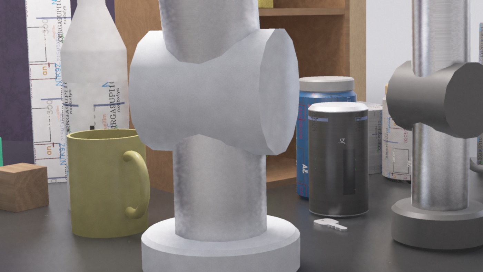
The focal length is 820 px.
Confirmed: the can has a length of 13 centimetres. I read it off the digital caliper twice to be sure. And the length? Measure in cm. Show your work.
Physical span = 13.0 cm (given)
No estimate is needed, so the answer is 13.0 cm.
